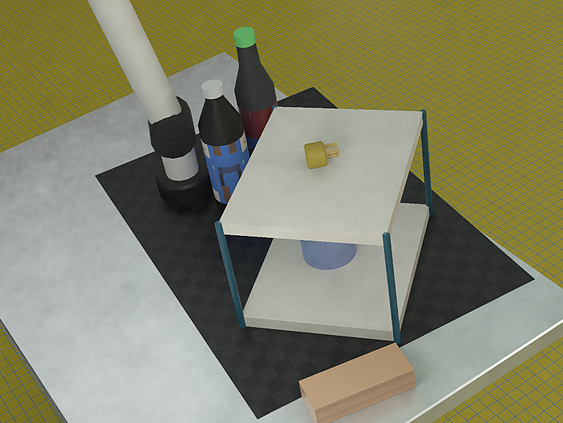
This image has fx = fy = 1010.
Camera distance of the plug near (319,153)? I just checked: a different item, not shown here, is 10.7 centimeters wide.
Maybe 124.3 centimeters.

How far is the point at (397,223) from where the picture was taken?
140 centimeters, roughly.

